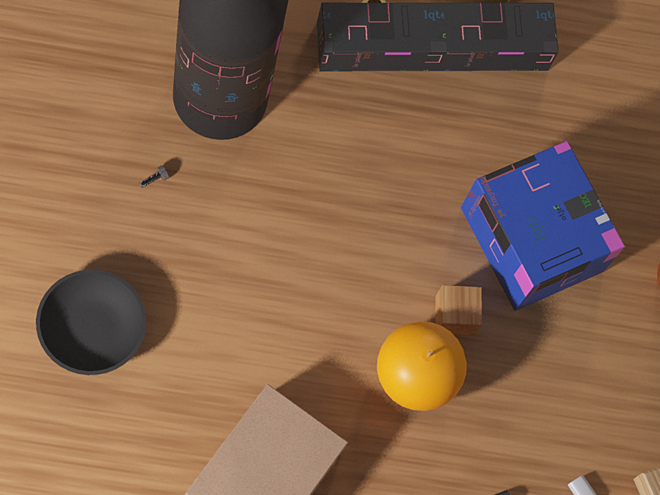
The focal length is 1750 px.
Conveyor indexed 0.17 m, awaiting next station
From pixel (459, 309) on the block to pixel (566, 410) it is 0.11 m.
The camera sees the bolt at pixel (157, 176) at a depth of 1.35 m.
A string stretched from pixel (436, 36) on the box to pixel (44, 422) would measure 0.43 m.
